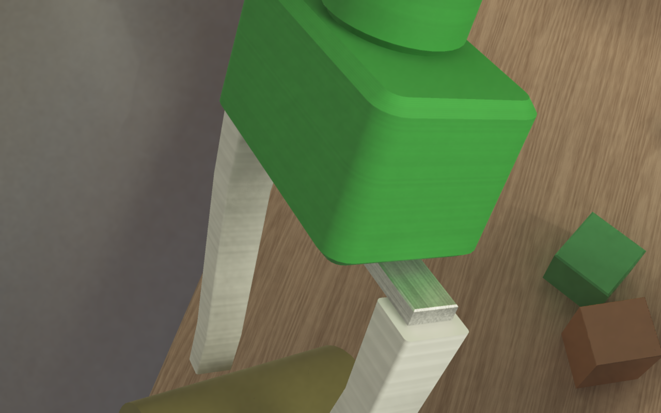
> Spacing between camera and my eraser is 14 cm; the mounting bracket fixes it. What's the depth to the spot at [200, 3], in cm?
~95.1 cm
